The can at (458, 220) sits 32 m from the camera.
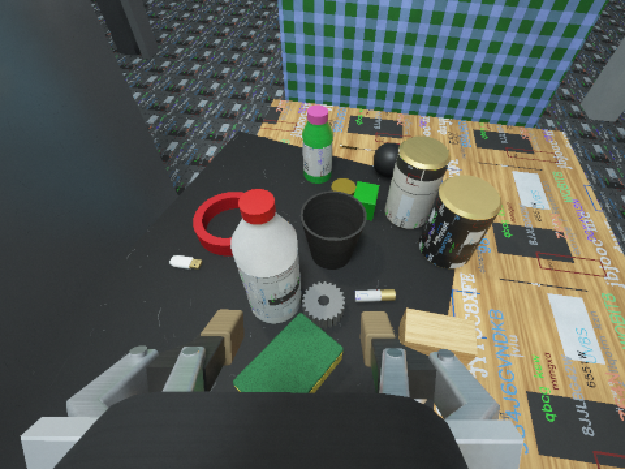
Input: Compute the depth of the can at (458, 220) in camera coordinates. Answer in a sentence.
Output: About 0.378 m, going by the photo. Is 32 m a typo?
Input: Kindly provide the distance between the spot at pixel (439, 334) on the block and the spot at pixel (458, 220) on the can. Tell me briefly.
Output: Looks like 0.129 m.
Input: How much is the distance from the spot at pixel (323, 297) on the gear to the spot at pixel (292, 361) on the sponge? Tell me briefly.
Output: About 0.088 m, straight-line.
